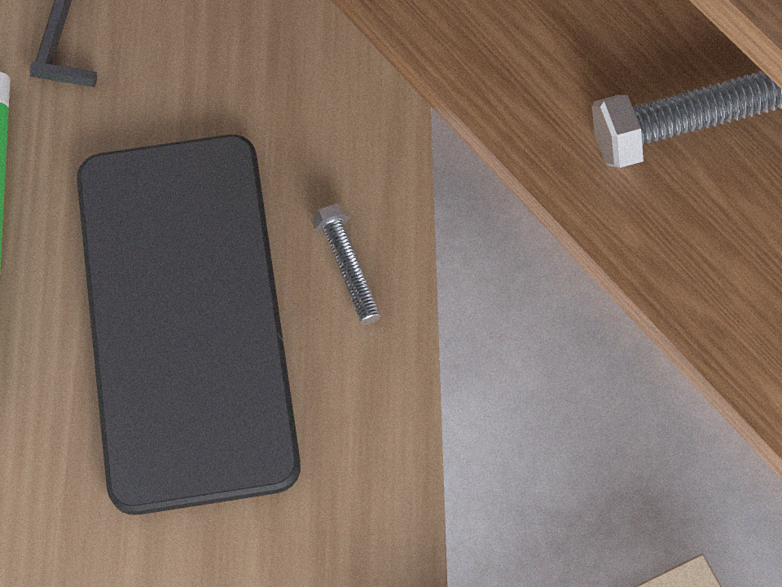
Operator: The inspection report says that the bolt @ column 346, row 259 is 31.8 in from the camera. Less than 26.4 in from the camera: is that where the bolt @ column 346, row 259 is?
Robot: no
